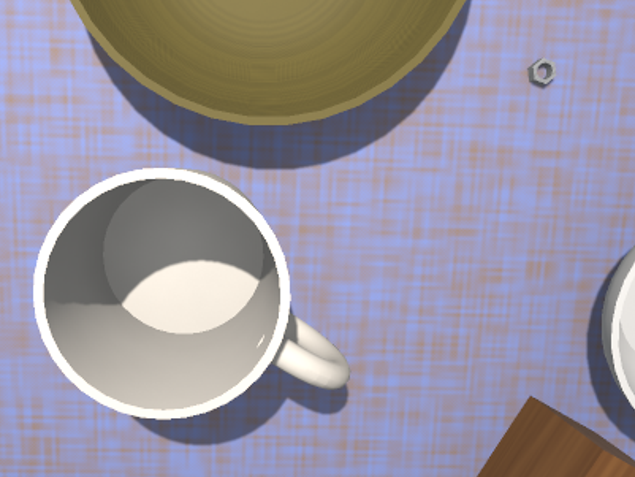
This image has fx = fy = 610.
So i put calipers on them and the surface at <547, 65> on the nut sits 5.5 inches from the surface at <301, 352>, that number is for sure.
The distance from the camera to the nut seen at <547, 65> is 9 inches.
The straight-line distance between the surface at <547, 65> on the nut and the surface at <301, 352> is 5.5 inches.
